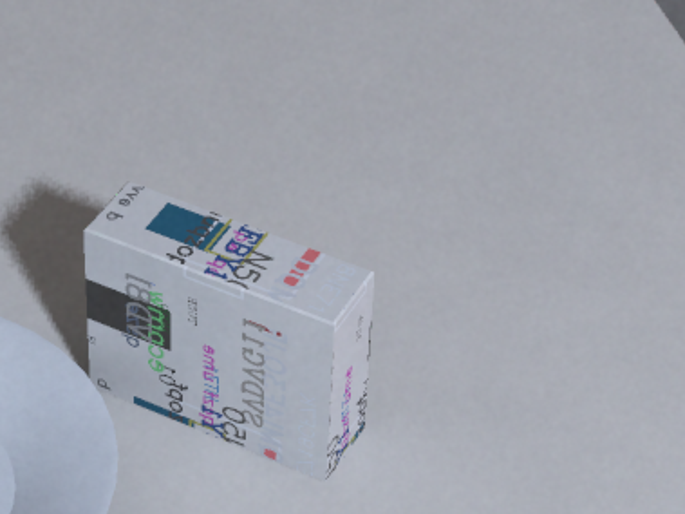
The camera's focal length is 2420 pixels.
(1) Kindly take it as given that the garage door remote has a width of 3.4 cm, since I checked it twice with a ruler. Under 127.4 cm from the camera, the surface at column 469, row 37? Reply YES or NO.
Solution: YES
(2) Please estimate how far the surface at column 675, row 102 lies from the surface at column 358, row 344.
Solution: Estimated: 23.1 cm.
